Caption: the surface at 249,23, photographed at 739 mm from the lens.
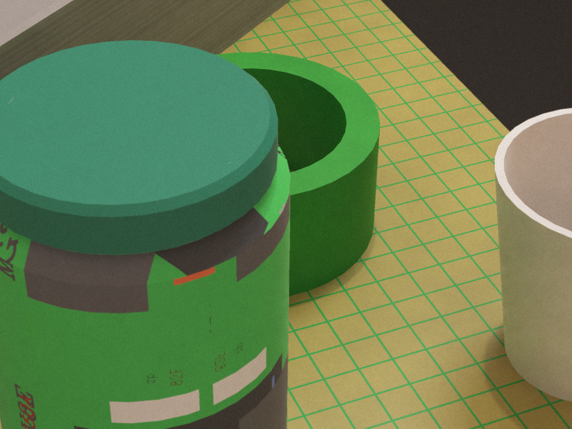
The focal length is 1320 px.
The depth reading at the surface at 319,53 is 724 mm.
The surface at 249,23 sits 739 mm from the camera.
